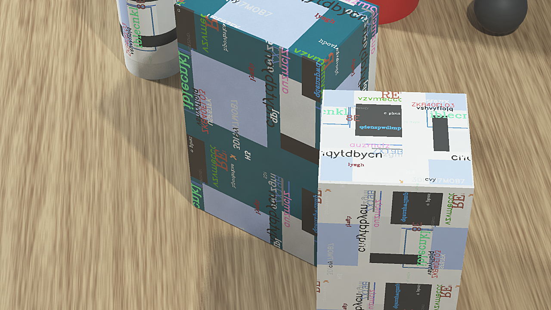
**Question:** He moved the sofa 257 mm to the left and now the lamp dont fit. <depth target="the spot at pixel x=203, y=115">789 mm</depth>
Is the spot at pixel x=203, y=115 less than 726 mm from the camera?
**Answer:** no

